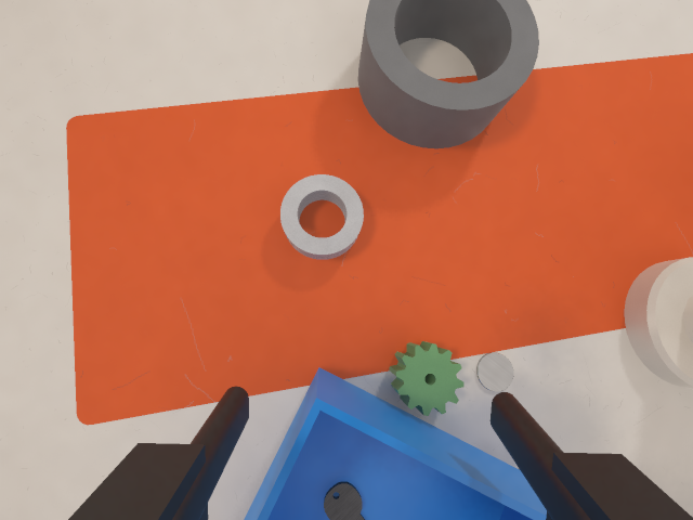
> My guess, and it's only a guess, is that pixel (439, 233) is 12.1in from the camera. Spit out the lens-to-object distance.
9.5in
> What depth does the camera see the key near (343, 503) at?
8in
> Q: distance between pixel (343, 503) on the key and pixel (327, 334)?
3.9in
